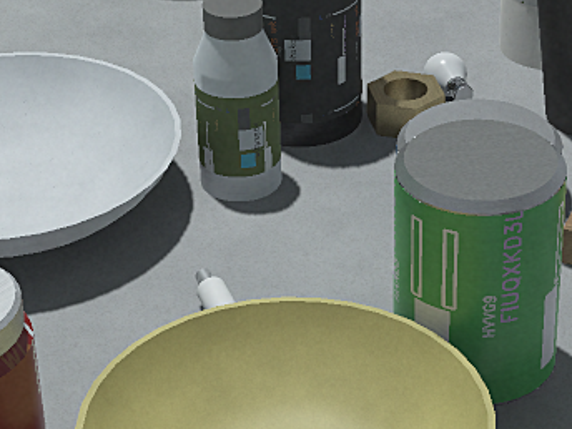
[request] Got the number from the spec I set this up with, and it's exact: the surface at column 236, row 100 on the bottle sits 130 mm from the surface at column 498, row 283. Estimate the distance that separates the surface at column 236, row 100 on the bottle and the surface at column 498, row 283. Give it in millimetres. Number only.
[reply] 130
